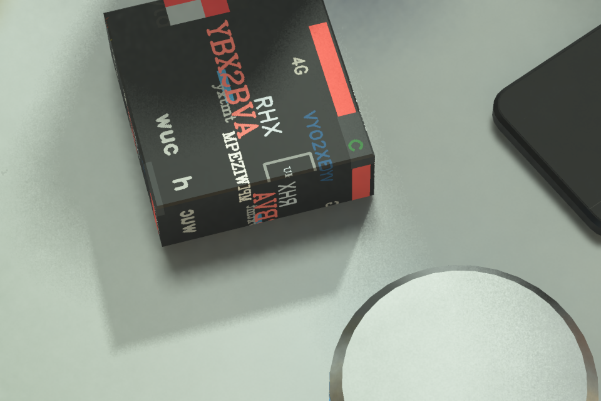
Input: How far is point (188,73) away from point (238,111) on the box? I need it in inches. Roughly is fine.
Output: Around 1 in
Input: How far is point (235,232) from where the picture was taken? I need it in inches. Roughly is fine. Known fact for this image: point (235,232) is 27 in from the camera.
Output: 27 in
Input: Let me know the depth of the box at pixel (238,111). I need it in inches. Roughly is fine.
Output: Around 27 in
